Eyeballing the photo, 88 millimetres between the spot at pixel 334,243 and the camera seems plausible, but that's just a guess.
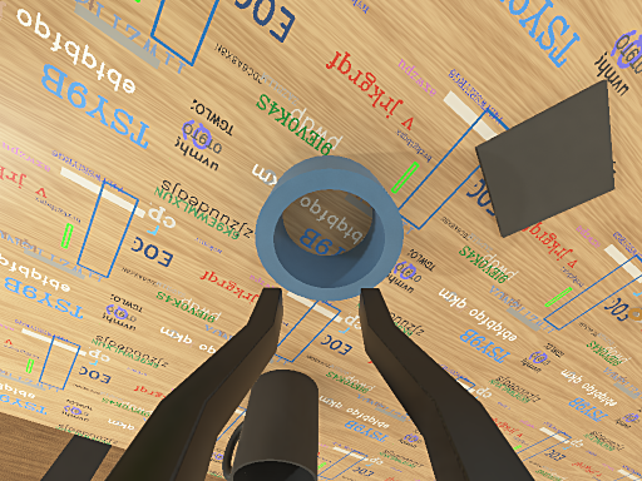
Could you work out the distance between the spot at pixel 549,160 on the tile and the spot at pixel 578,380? ~297 millimetres
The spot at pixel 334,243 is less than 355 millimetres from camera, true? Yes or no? yes
